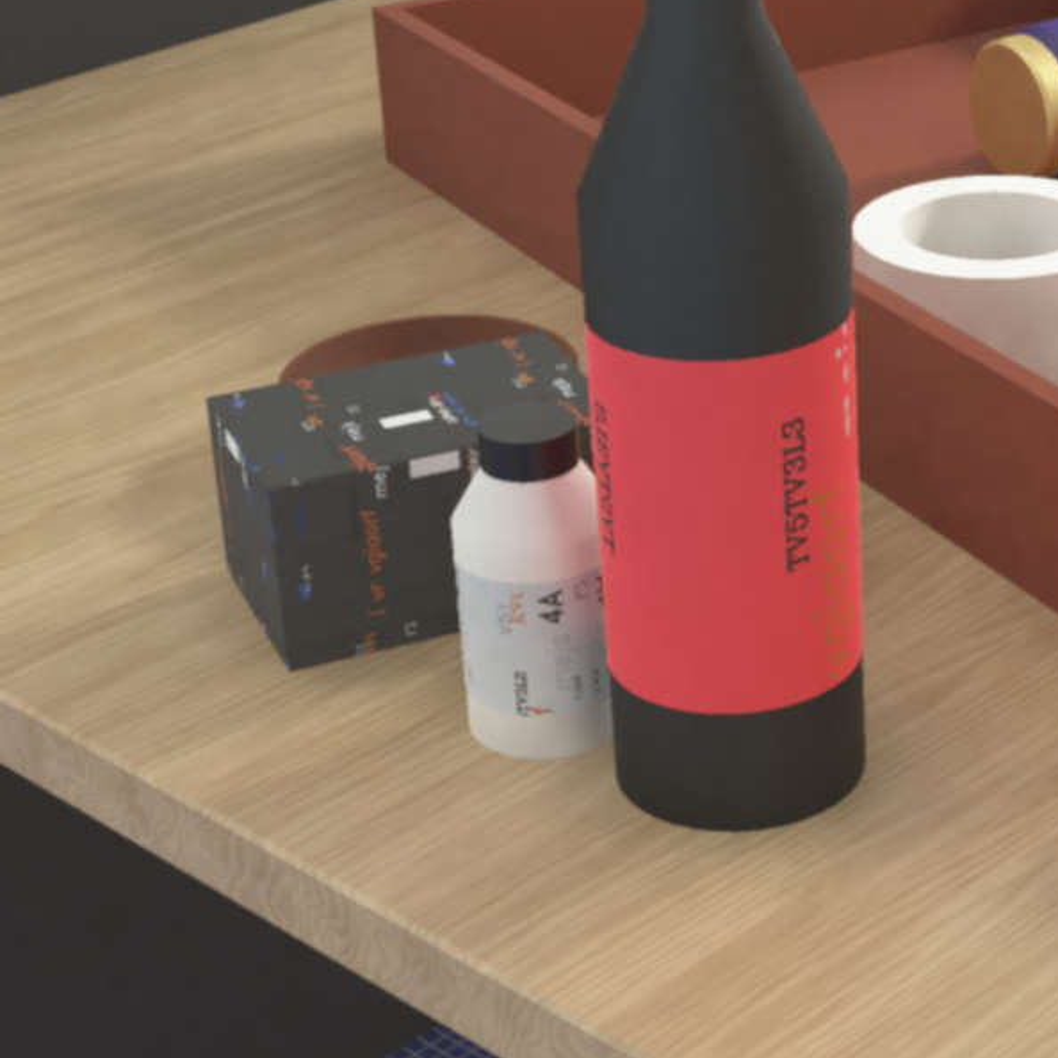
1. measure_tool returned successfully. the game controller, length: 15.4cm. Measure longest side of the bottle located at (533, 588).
That's around 10.9cm.
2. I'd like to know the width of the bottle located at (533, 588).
4.4cm wide.
